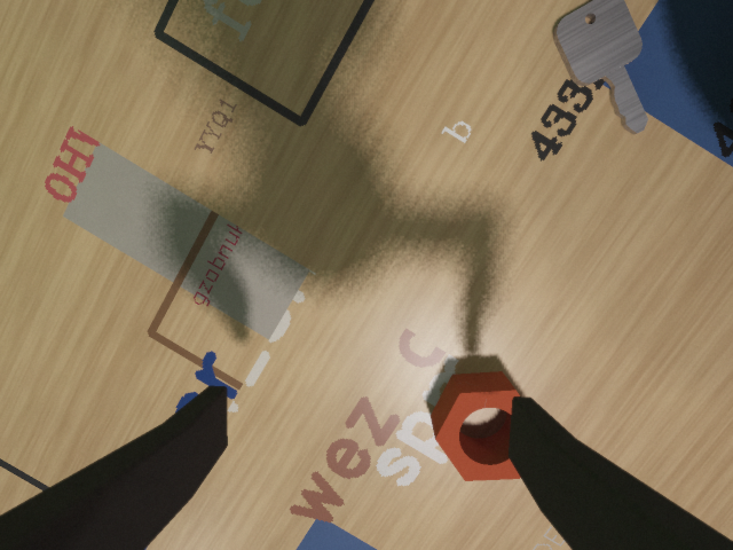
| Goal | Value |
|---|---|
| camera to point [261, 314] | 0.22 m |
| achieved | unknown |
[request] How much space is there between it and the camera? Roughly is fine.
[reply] About 0.18 m.
